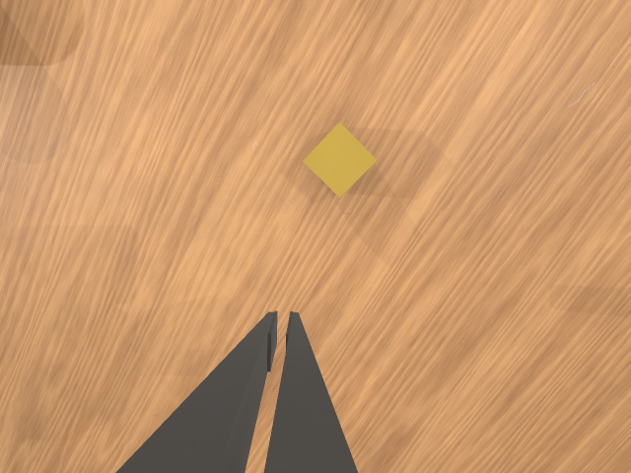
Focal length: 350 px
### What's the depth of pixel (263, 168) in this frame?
Close to 8.6 inches.

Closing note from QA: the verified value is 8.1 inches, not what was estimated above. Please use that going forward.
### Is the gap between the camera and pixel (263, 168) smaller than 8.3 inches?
Yes.

